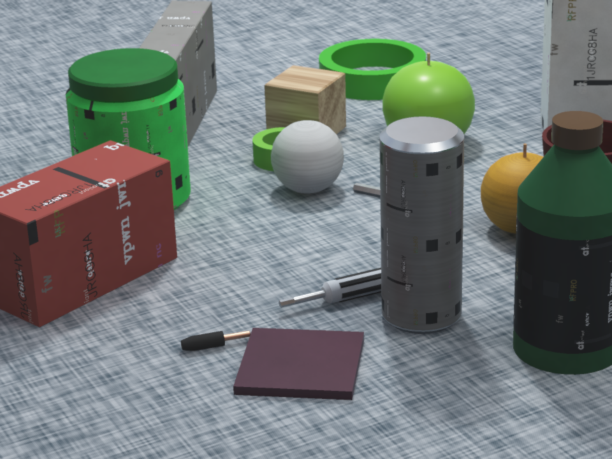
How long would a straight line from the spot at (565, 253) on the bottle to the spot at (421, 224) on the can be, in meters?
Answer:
0.1
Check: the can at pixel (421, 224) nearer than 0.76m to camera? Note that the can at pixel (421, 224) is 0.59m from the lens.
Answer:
yes
